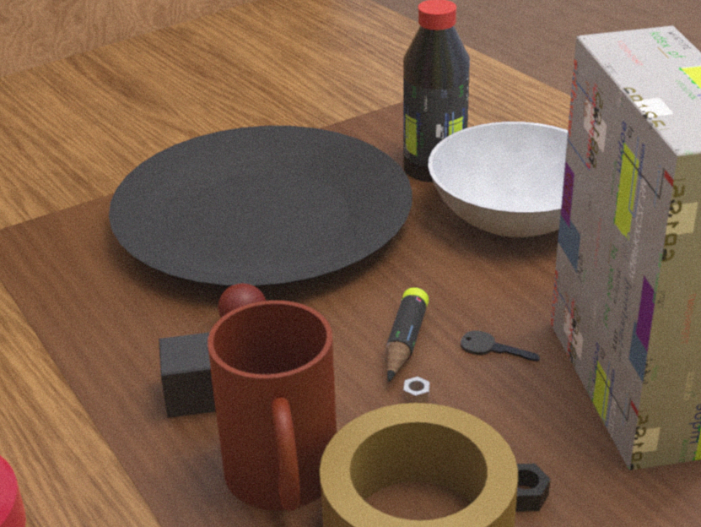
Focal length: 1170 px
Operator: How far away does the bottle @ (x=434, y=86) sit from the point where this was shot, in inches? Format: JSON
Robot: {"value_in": 36.9}
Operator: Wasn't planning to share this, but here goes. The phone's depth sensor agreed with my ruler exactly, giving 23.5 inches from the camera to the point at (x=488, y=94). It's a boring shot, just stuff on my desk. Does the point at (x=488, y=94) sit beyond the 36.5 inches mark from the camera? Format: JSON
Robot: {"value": false}
